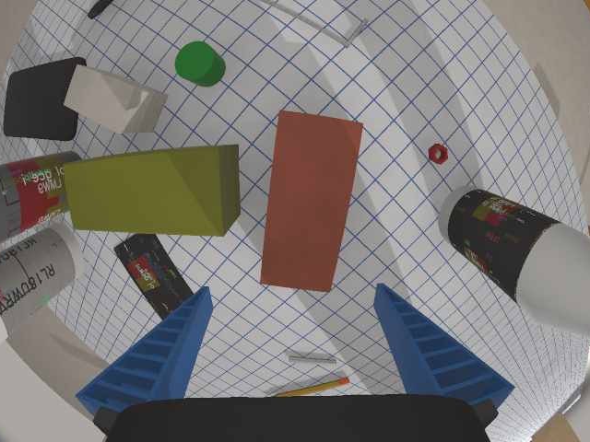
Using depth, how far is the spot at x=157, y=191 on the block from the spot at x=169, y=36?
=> 12.1 cm
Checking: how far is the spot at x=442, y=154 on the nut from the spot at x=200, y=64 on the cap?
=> Somewhere around 17.1 cm.
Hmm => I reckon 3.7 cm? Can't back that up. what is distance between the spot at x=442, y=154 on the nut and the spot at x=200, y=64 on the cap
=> Roughly 17.1 cm.
